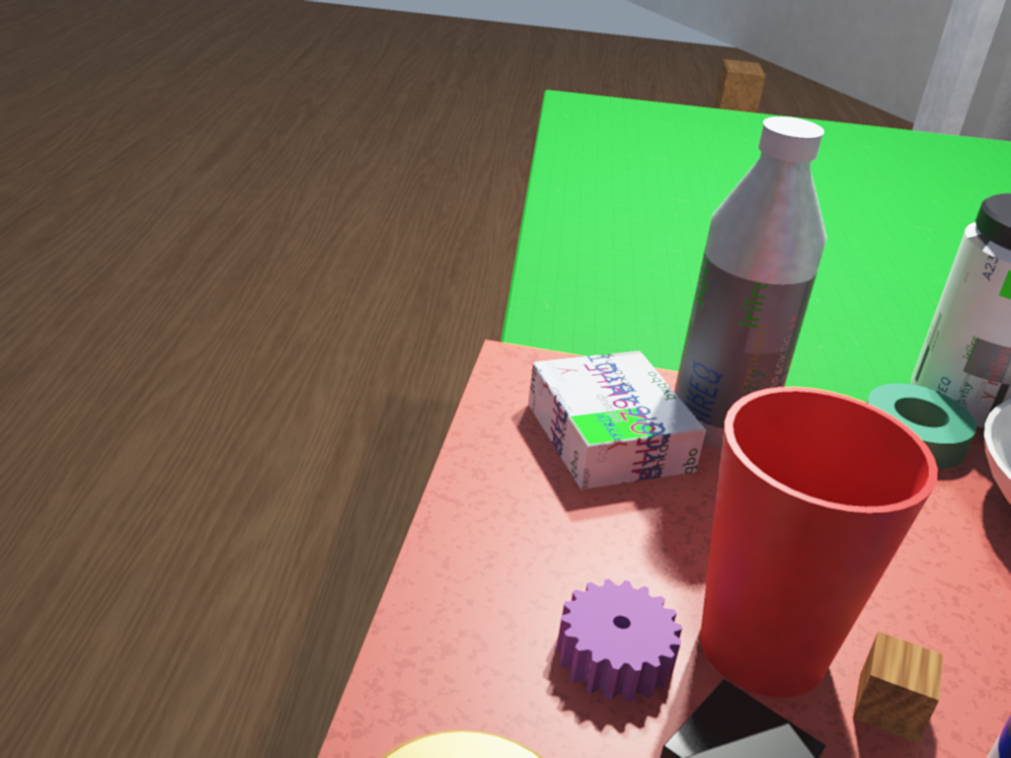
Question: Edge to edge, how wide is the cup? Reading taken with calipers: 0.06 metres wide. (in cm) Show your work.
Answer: Real size = 6.0 cm (from the question)
No estimate is needed, so the answer is 6.0 cm.
